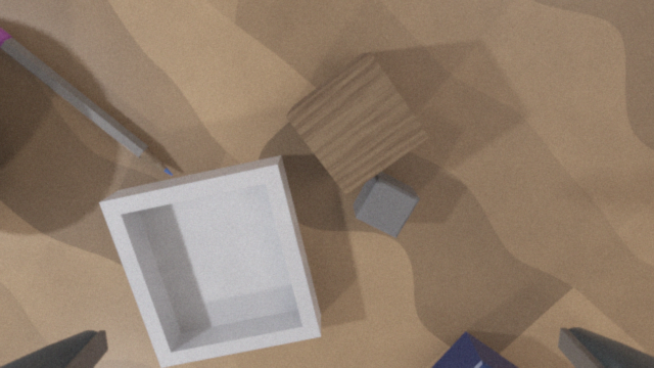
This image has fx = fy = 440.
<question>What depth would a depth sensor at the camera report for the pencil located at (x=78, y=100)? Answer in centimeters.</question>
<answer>20.1</answer>
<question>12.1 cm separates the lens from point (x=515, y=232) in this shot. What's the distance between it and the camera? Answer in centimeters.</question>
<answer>12.1</answer>
